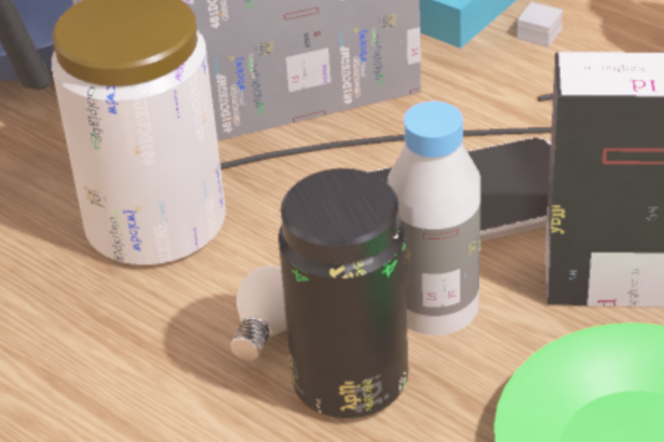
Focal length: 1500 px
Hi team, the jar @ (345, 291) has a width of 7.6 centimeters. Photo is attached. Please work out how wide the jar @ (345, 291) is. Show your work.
Physical size ≈ 7.6 cm (given)
Answer: 7.6 cm
